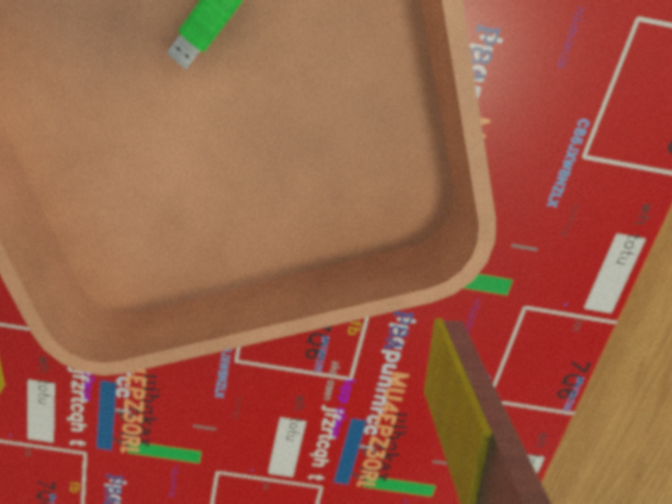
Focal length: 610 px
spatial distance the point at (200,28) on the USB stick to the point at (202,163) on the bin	7cm
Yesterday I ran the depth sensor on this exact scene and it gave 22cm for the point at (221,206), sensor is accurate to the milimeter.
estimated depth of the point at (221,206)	22cm
